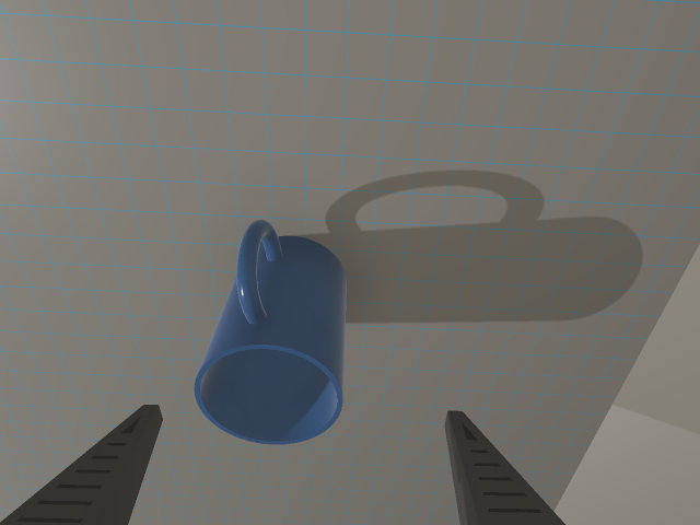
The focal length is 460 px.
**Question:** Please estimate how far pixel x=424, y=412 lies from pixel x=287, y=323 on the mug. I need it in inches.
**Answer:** The straight-line distance between pixel x=287, y=323 on the mug and pixel x=424, y=412 is 8.8 inches.

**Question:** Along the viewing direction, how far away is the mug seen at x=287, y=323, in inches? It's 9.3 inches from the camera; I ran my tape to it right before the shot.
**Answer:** The depth of the mug seen at x=287, y=323 is 9.3 inches.

